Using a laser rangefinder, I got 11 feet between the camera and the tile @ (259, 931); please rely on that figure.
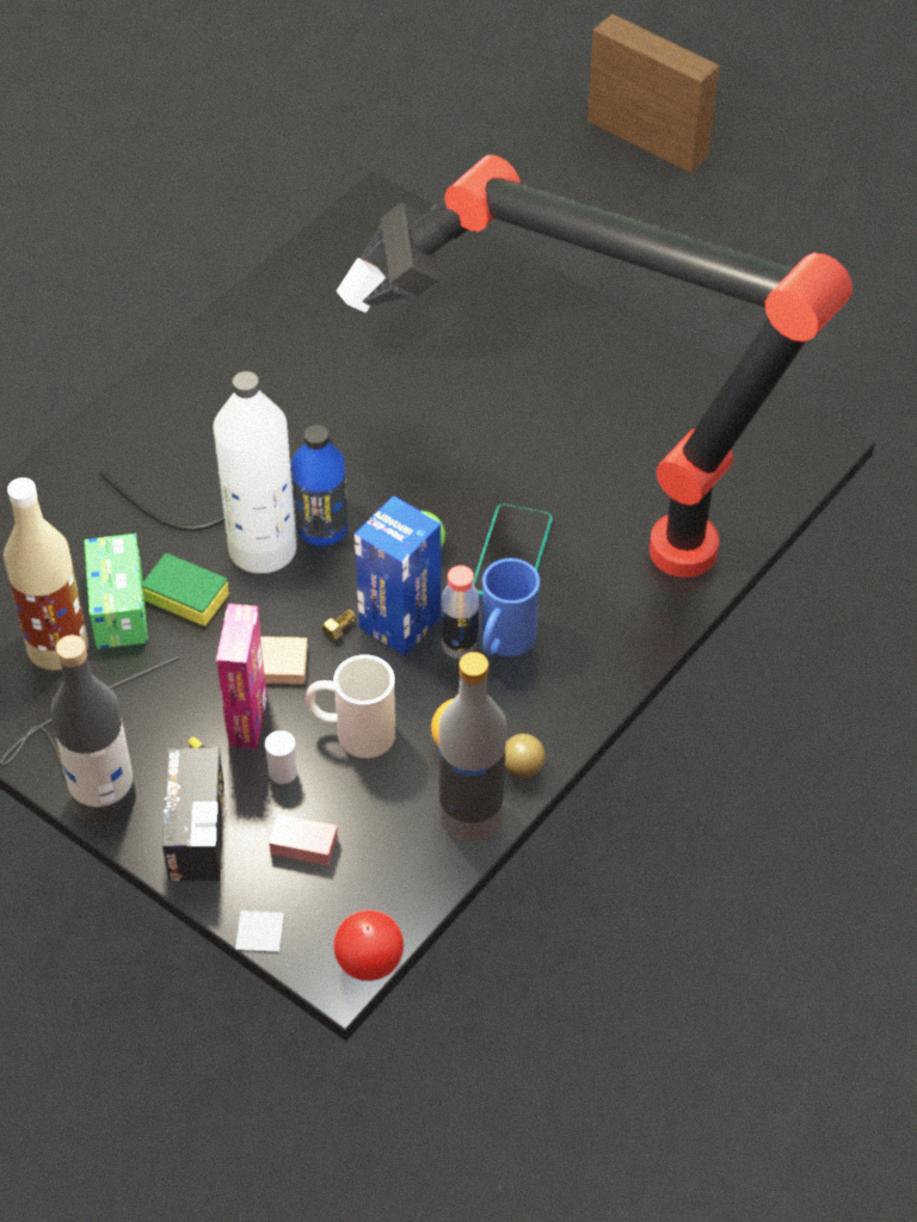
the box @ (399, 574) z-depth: 12 feet
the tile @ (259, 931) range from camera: 11 feet
